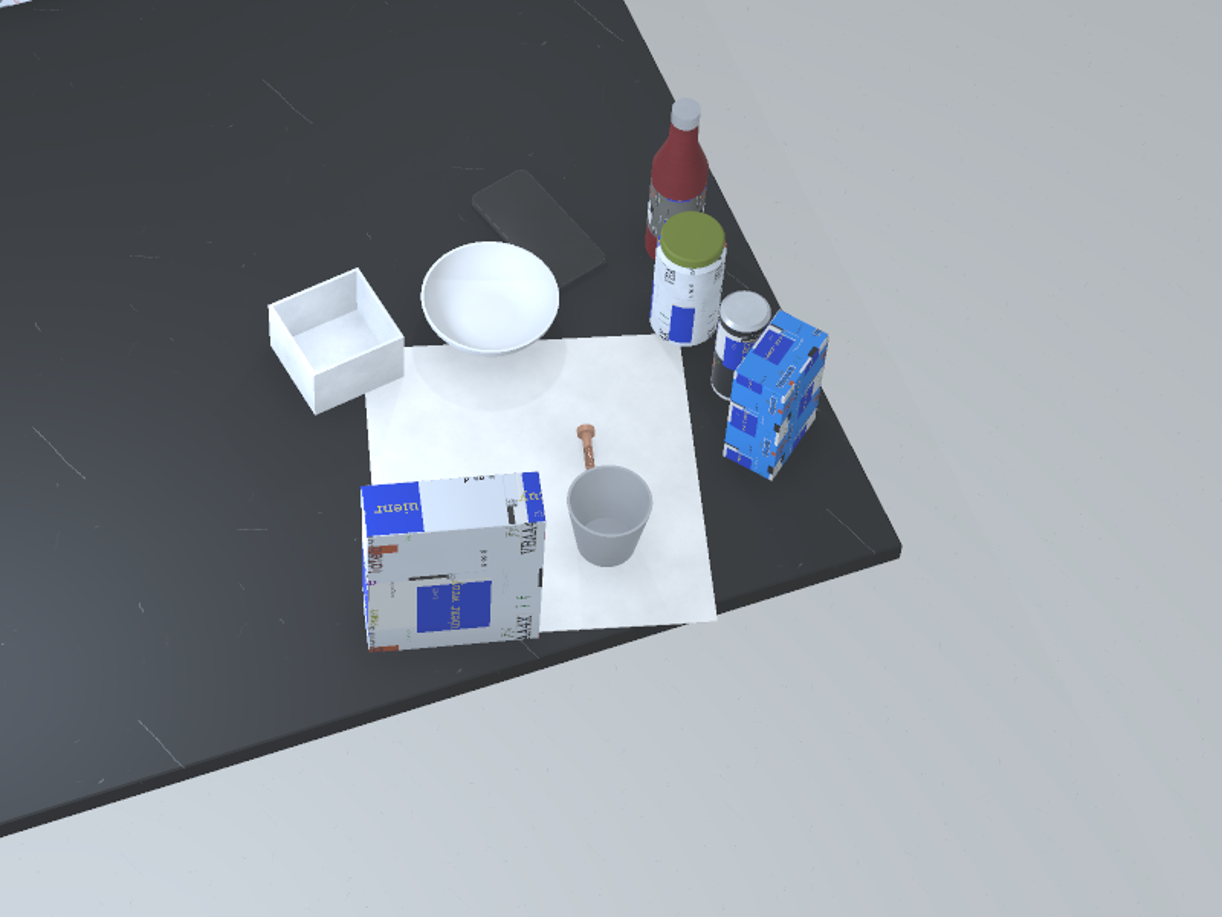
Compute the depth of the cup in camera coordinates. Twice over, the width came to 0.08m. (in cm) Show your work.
Real size ≈ 8.0 cm (your figure)
Endpoints: (570, 515), (648, 515)
Apparent size = 648 − 570 = 78 px
Focal length ≈ 3480 px
Depth = focal length × real size ÷ apparent size = 3480 × 8.0 ÷ 78 = 356.9 cm
